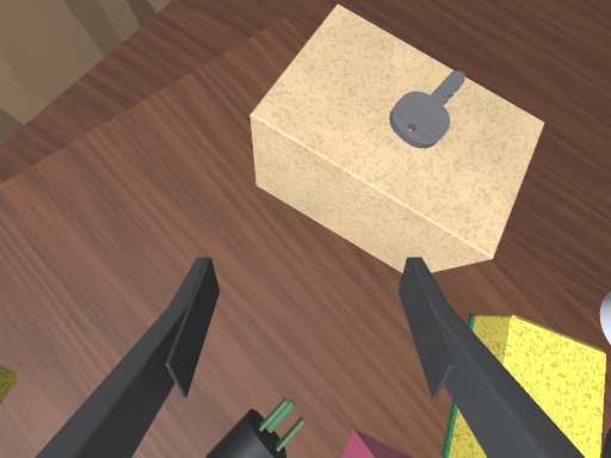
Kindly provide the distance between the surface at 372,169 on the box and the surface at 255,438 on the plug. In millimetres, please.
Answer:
137 mm
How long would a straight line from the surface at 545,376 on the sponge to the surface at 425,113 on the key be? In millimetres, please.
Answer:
152 mm
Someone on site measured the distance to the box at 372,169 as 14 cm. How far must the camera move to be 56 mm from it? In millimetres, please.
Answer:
84 mm
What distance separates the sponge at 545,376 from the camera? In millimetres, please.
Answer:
168 mm
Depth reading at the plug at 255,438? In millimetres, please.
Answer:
149 mm
